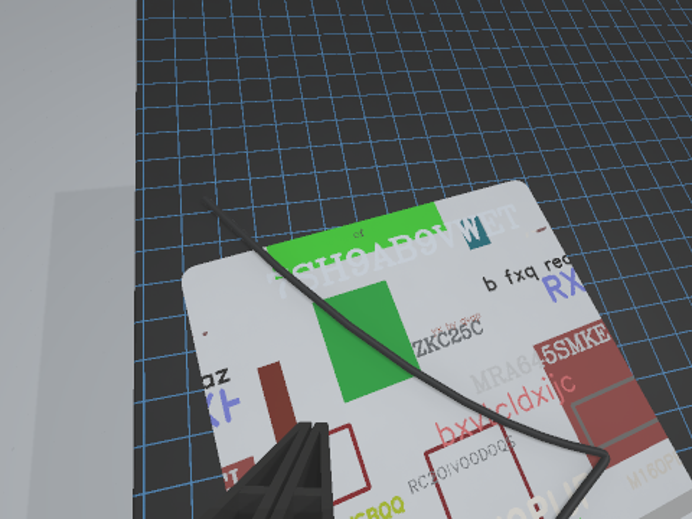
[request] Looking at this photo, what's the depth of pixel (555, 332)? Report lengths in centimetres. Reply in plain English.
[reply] Pixel (555, 332) sits 33.9cm from the camera.
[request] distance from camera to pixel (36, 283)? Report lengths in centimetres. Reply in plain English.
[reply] Seen from the camera, pixel (36, 283) lies at a depth of 107.3cm.
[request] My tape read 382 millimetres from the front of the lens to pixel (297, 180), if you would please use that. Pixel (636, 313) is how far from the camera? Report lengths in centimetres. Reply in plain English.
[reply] The z-distance from the camera to pixel (636, 313) is 35cm.
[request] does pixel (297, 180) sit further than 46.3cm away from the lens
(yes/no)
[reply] no
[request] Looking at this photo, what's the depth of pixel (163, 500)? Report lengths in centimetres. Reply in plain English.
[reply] Measured from the camera, pixel (163, 500) is 28.2cm away.
